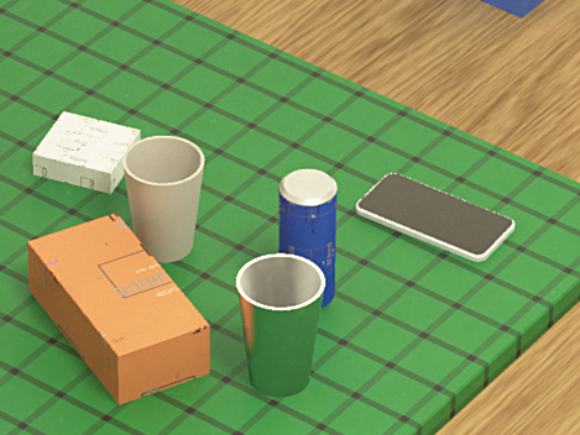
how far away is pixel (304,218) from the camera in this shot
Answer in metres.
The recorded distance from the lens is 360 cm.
The range from the camera to pixel (304,218) is 3.6 m.
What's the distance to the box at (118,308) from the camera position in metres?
Along the camera's viewing axis, the box at (118,308) is 3.58 m out.
